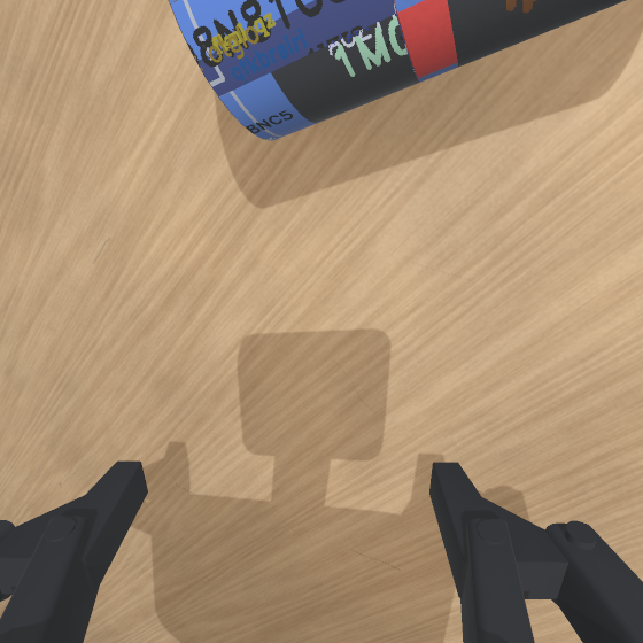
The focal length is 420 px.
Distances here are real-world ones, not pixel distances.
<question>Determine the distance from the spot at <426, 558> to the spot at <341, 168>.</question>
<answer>Approximately 10.6 centimetres</answer>
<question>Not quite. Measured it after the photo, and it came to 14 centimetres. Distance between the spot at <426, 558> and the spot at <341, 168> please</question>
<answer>14 centimetres</answer>
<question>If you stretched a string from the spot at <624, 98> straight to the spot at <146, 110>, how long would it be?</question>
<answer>Approximately 11.9 centimetres</answer>
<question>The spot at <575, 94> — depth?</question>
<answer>Approximately 9 centimetres</answer>
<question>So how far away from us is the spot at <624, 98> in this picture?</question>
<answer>Approximately 8.8 centimetres</answer>
